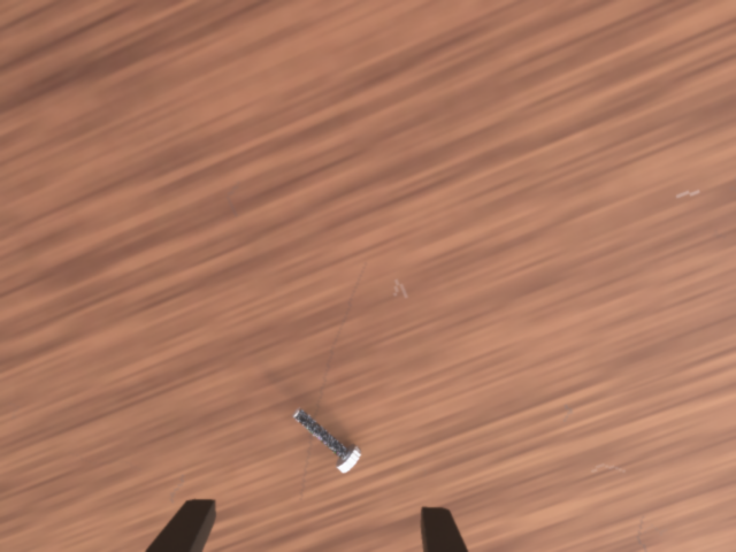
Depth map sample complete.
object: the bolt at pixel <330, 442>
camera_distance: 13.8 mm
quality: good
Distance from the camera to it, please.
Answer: About 13.8 cm, going by the photo. Is 13.8 mm a typo?
